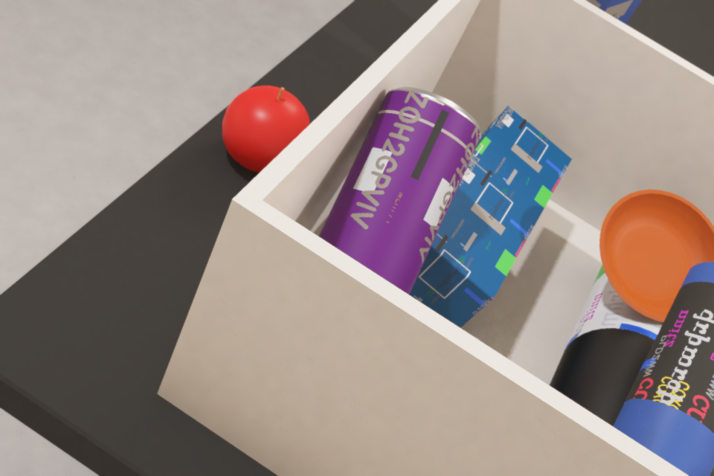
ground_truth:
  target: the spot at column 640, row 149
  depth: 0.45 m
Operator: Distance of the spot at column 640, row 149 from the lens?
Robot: 0.45 m
